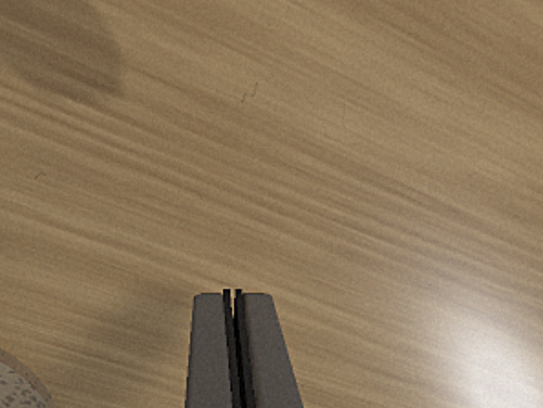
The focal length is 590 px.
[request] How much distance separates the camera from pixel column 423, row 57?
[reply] 12.6 centimeters
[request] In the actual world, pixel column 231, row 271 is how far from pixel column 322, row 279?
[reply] 2.5 centimeters
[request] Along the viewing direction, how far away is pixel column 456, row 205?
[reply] 15.4 centimeters
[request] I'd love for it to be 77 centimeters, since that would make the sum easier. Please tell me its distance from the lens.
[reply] 15.4 centimeters
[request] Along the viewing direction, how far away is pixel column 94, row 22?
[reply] 11.1 centimeters
